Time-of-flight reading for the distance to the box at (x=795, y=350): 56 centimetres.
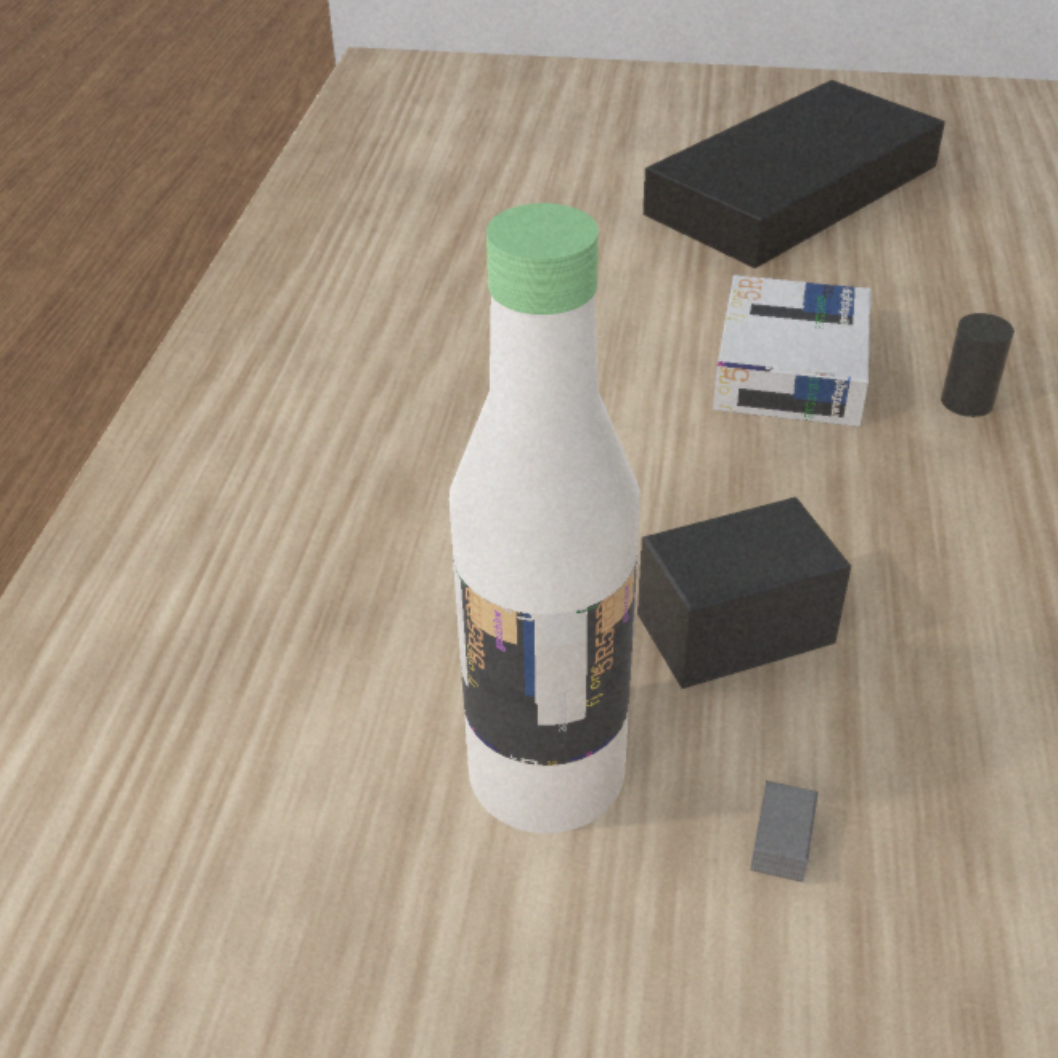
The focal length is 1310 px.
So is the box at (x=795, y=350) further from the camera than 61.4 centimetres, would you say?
nope

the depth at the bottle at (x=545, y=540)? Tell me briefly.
That's 32.8 centimetres.

